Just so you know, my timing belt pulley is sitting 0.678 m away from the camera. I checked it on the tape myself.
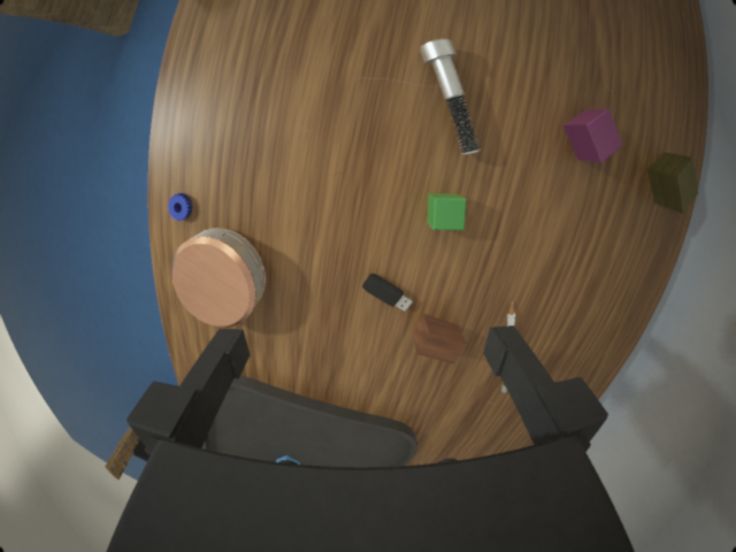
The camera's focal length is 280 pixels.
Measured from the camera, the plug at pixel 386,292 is 0.239 m away.
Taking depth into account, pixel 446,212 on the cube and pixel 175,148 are 0.237 m apart.
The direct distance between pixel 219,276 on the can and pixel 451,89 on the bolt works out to 0.225 m.
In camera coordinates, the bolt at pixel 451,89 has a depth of 0.163 m.
